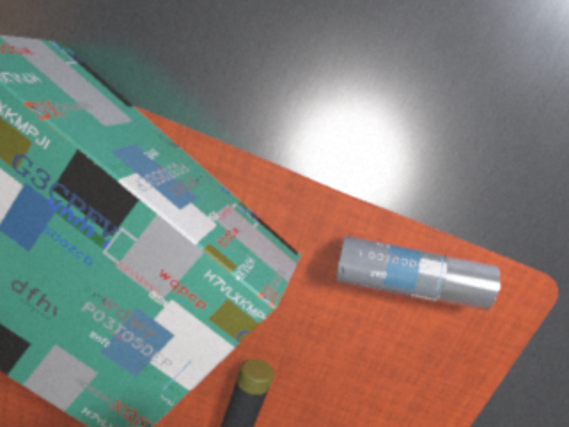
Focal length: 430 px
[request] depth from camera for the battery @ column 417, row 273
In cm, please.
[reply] The camera sees the battery @ column 417, row 273 at a depth of 17.5 cm.
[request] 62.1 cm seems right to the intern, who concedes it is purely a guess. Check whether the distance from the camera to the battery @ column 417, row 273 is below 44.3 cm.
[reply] yep
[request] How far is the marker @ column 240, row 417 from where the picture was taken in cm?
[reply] Relative to the camera, the marker @ column 240, row 417 sits at a depth of 22 cm.
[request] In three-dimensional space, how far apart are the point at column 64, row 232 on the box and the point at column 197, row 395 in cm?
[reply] The distance from the point at column 64, row 232 on the box to the point at column 197, row 395 is 12.7 cm.
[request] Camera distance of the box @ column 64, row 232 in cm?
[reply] The box @ column 64, row 232 sits 16.5 cm from the camera.
